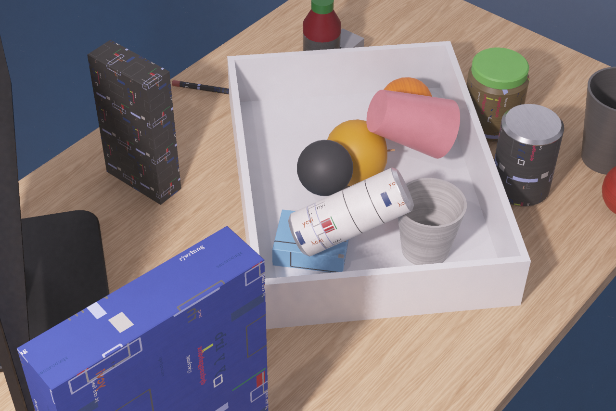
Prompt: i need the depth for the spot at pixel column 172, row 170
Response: 1316 mm

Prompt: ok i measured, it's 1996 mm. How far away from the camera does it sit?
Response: 1996 mm

